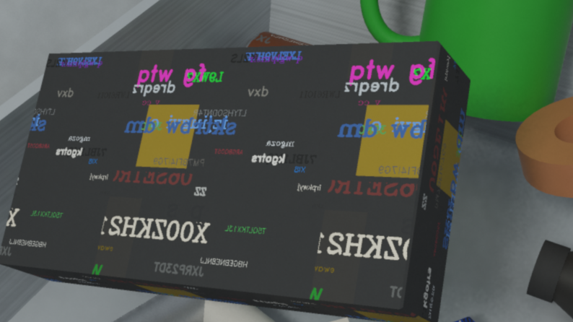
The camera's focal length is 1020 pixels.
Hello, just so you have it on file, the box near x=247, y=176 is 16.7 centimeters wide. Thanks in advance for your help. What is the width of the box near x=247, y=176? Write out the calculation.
Real size ≈ 16.7 cm, as given
So the width is 16.7 cm.
